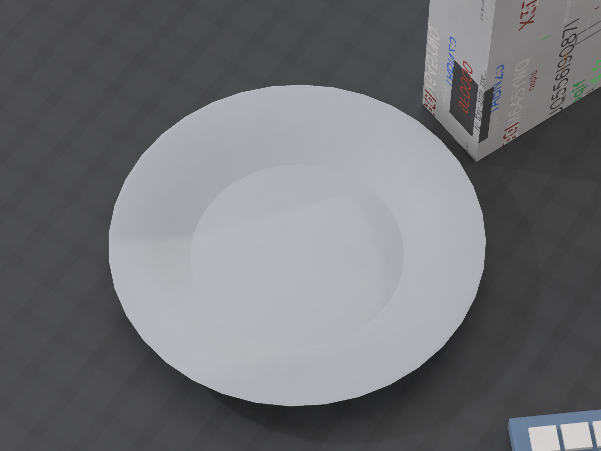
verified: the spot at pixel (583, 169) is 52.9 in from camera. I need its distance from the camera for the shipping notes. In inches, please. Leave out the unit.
52.9
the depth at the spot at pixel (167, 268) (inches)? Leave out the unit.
50.8
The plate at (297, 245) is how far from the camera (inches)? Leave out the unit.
51.4
